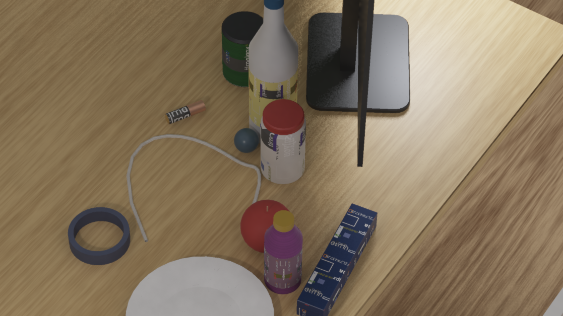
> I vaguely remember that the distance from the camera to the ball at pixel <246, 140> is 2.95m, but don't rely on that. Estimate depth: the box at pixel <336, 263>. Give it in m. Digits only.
2.52
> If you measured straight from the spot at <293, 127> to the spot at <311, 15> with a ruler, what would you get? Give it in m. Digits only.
0.39
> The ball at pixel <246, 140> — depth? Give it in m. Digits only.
2.68
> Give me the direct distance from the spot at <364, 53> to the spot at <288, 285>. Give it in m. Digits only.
0.37
